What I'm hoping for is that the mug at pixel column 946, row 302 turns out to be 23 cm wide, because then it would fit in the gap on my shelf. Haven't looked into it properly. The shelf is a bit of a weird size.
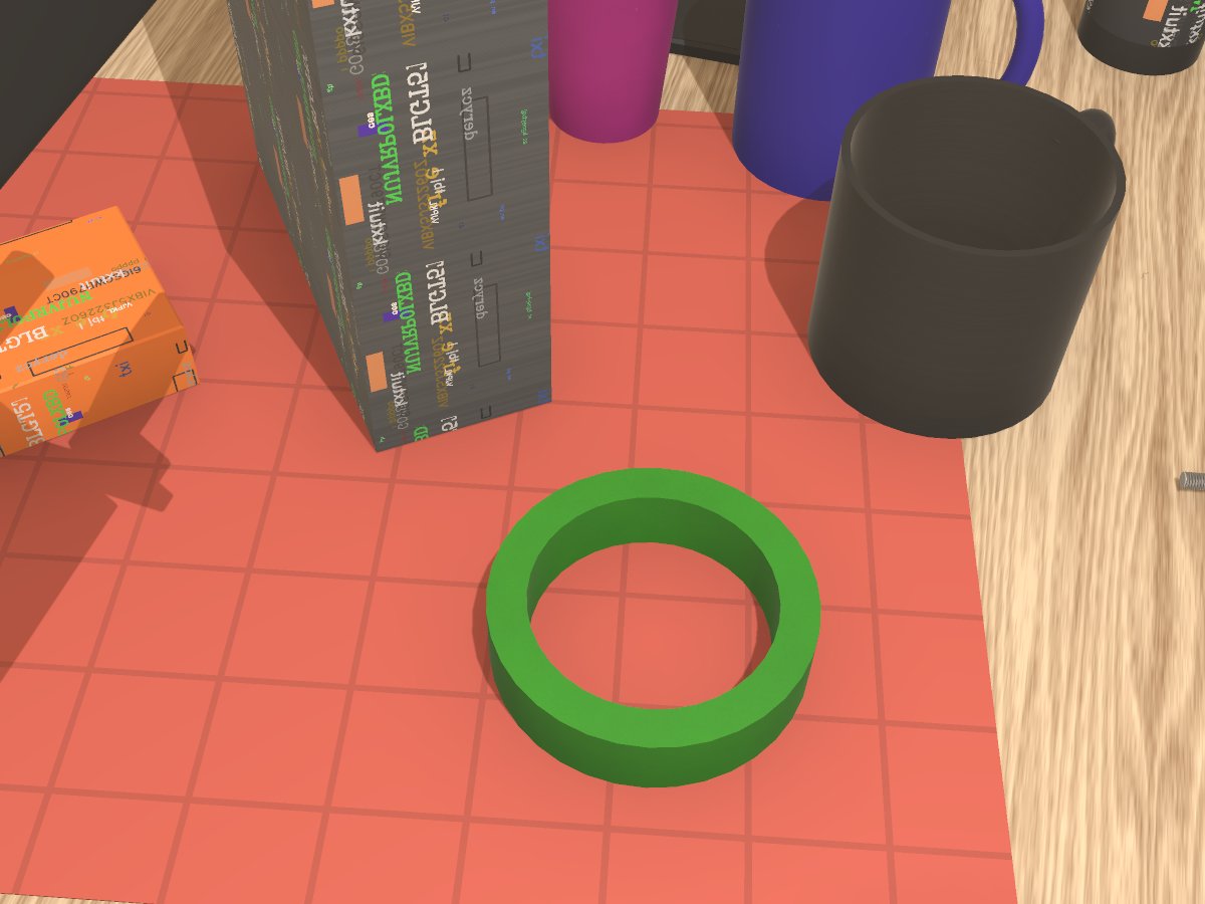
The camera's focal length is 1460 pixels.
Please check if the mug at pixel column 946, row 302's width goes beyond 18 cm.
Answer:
No
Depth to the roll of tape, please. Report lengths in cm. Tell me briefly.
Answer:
Measured from the camera, the roll of tape is 41 cm away.
